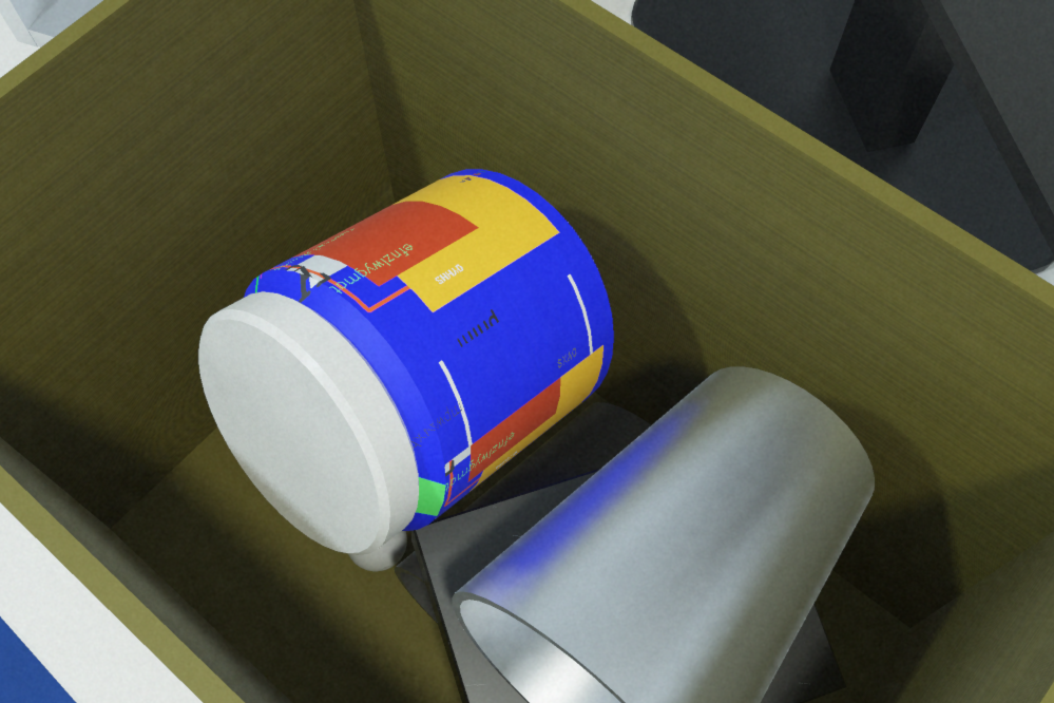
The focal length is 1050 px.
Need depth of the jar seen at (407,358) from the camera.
Around 10.9 in

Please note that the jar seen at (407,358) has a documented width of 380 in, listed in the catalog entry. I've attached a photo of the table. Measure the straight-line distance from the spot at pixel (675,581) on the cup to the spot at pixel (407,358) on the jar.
Around 3.5 in

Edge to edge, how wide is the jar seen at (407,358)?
That 380 in doesn't fit this picture. I'd estimate 3.3 in.

